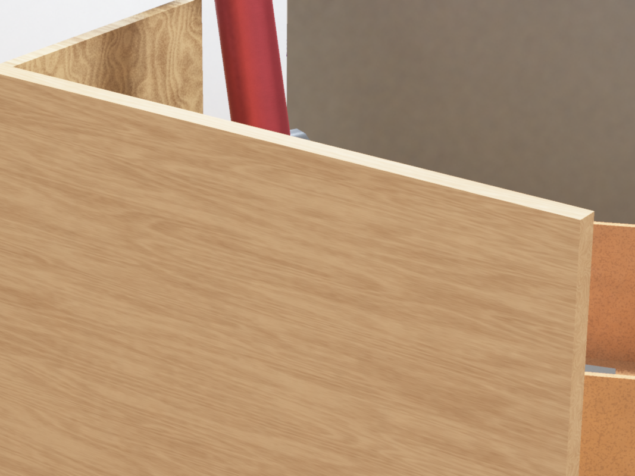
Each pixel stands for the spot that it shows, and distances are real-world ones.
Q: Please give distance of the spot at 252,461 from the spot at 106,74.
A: Somewhere around 1.03 m.
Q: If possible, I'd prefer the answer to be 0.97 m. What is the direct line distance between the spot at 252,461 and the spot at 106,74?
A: Approximately 1.03 m.
